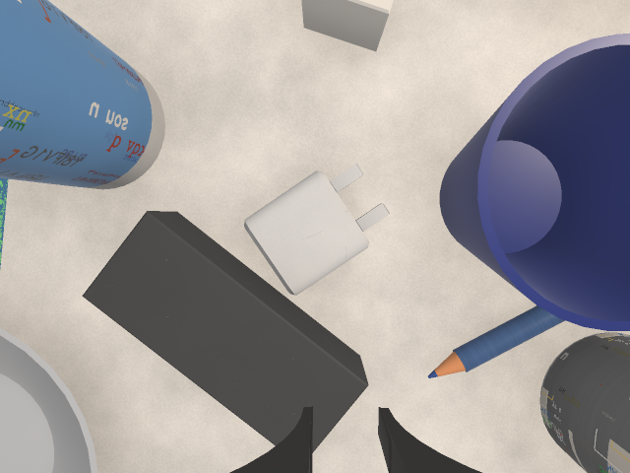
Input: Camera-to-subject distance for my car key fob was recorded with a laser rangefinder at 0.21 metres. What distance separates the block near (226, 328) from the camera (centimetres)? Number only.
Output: 15.7
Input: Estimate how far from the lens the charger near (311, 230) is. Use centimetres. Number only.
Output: 17.6
